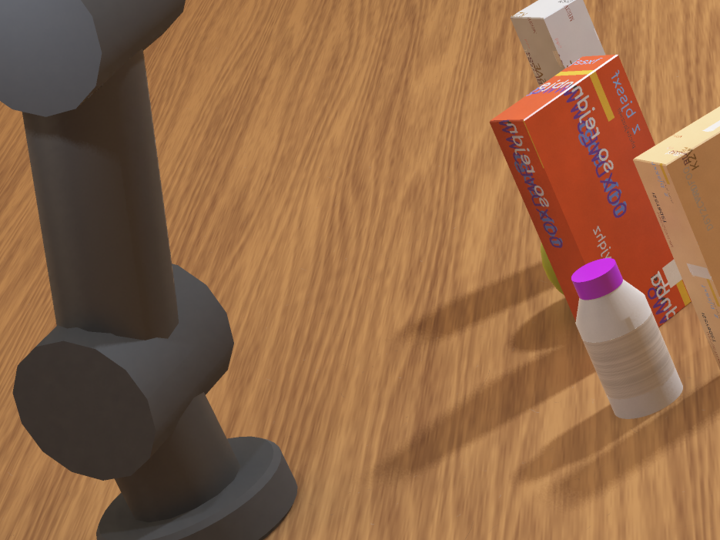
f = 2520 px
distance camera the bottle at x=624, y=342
1.58 m

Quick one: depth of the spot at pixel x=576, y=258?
1.68 m

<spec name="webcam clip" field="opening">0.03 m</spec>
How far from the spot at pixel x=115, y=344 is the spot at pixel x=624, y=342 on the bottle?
0.32 m

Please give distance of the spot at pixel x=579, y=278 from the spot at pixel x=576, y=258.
0.09 m

